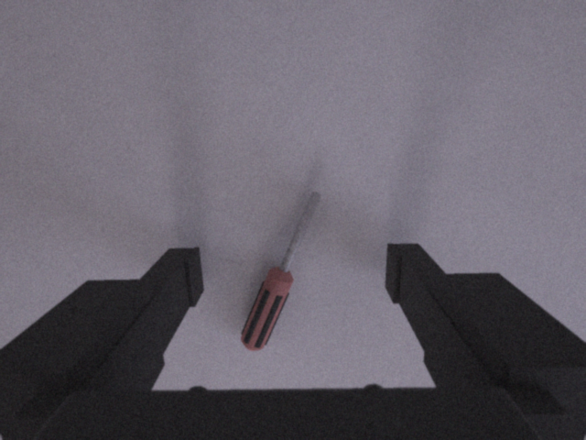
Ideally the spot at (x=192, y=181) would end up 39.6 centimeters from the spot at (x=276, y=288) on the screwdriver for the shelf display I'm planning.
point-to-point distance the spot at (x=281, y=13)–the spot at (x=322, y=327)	14.1 centimeters
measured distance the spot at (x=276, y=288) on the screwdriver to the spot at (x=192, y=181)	6 centimeters
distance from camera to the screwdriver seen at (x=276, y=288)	15.5 centimeters
